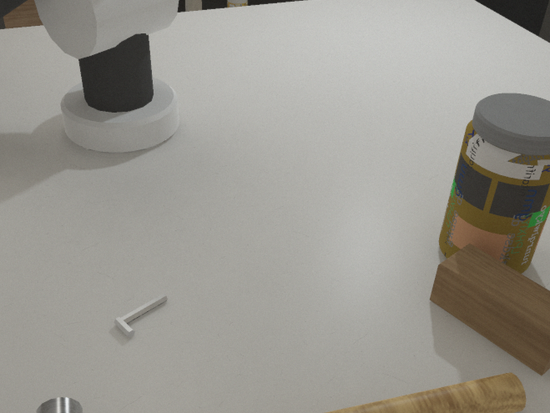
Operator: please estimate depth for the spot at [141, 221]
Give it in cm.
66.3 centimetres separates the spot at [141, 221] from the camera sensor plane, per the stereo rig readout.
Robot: 66.3 centimetres
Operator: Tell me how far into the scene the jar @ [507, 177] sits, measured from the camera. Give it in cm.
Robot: roughly 53.8 centimetres
